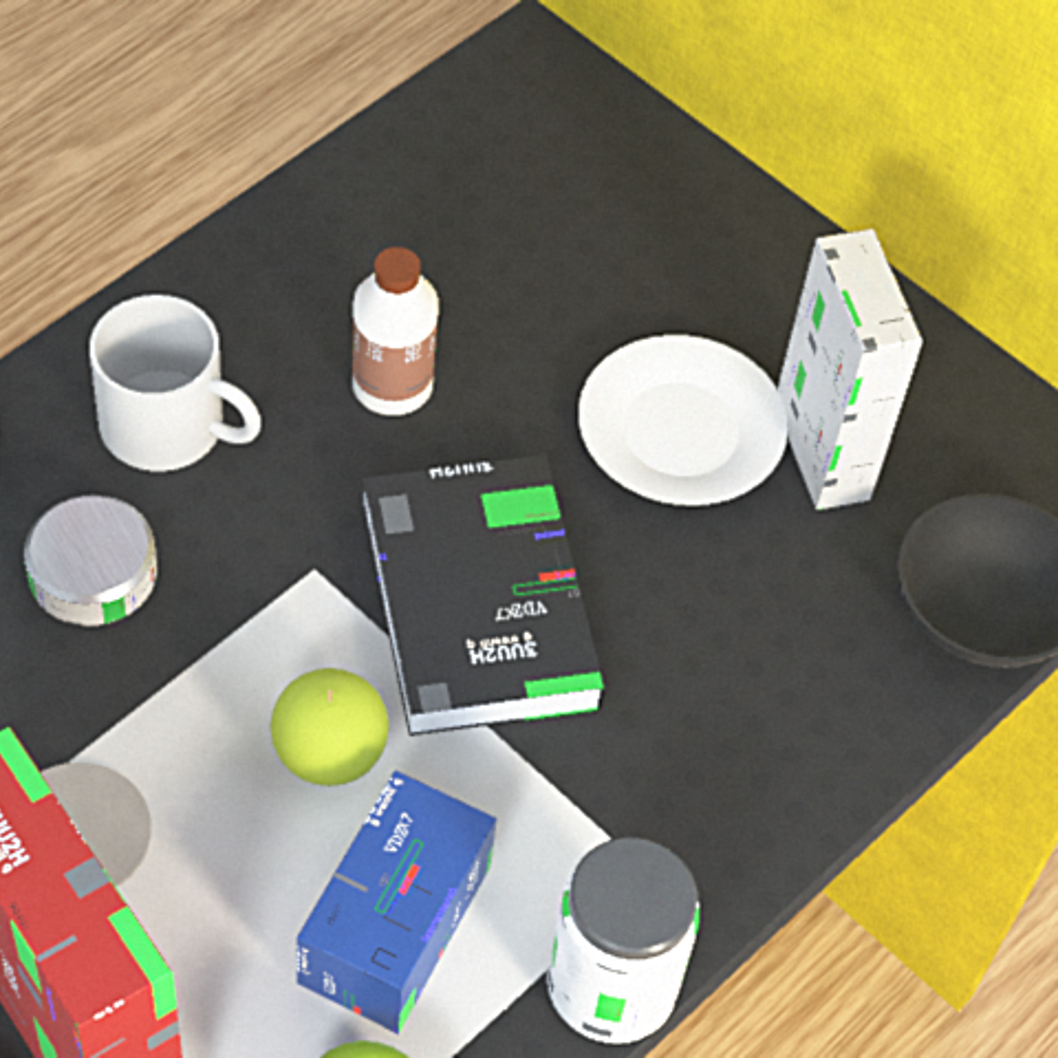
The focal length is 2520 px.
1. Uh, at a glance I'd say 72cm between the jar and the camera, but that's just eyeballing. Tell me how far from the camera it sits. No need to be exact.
Close to 140cm.
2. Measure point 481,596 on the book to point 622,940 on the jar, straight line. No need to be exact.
Roughly 31cm in a straight line.
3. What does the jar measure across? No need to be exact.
Looks like 7cm.
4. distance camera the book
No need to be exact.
I'd estimate 164cm.
